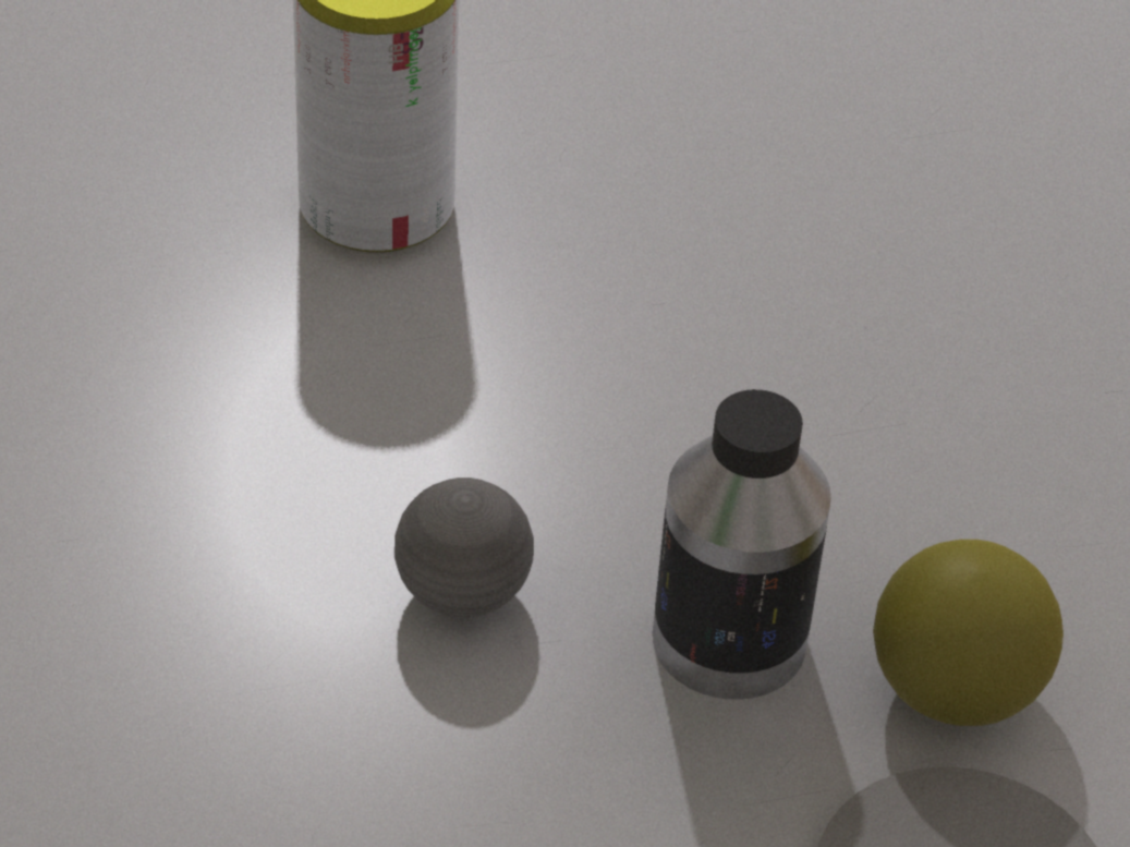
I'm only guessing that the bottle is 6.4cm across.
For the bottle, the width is 5.6cm.
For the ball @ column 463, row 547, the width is 5cm.
